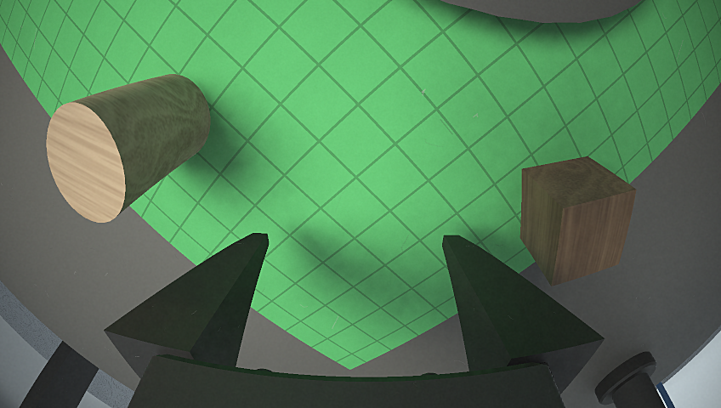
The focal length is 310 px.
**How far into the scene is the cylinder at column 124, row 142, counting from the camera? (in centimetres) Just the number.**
7.7

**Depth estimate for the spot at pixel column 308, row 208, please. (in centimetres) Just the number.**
15.6

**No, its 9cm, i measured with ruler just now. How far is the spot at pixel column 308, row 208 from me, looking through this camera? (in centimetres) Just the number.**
9

